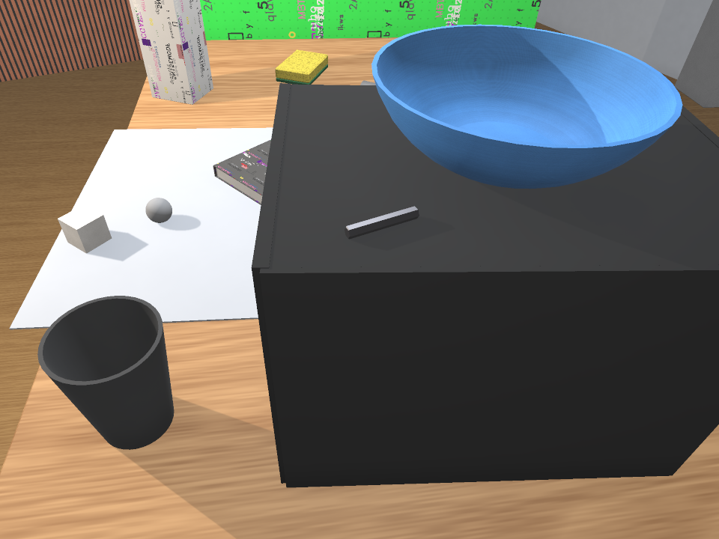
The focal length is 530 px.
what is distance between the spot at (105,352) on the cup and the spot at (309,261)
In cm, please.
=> I get 25 cm.
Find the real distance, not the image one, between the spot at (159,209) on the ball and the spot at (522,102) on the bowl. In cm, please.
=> roughly 42.2 cm
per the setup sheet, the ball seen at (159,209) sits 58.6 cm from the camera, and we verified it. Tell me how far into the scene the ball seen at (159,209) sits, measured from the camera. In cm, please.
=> I'll go with the given 58.6 cm.
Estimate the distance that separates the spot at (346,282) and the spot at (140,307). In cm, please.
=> 20.5 cm
